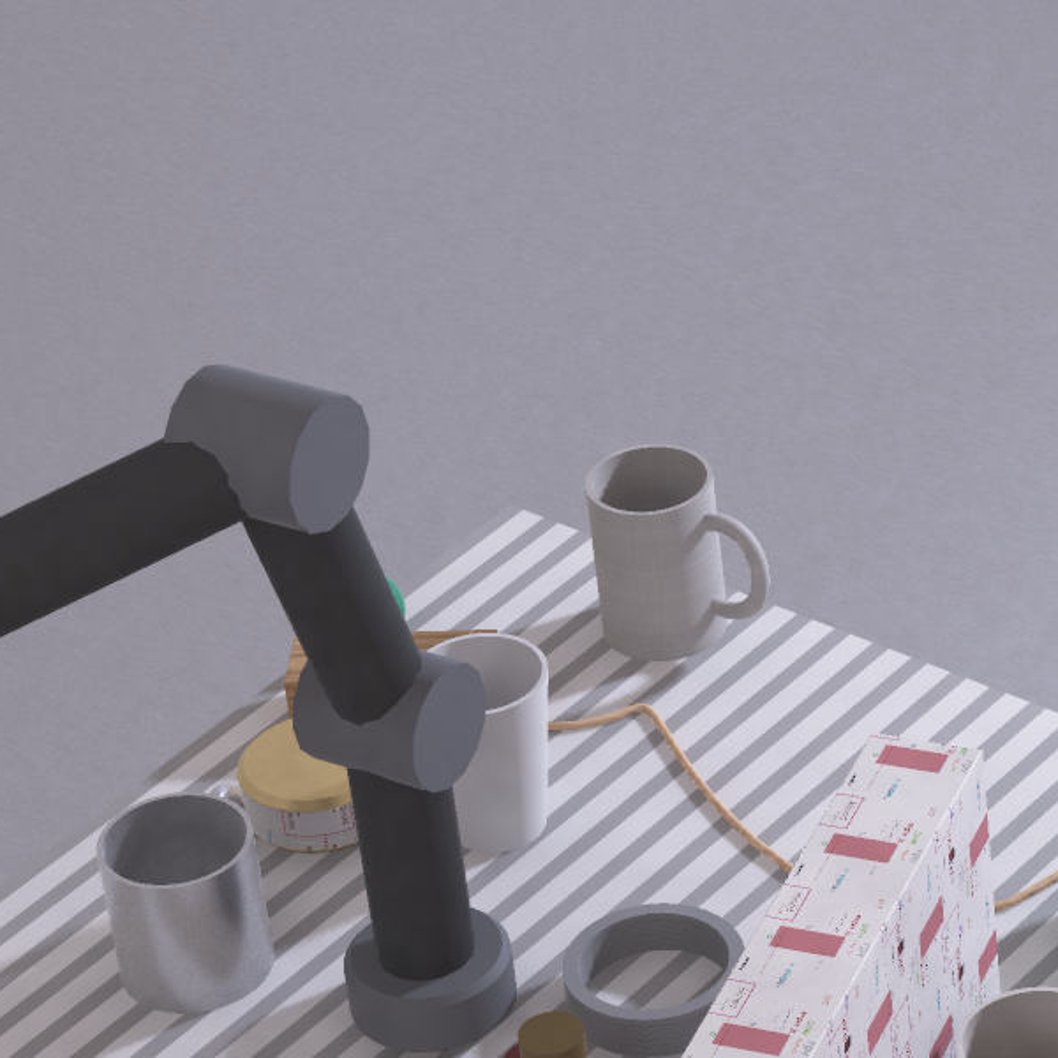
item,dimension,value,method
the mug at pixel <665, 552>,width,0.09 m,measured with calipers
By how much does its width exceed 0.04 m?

0.05 m

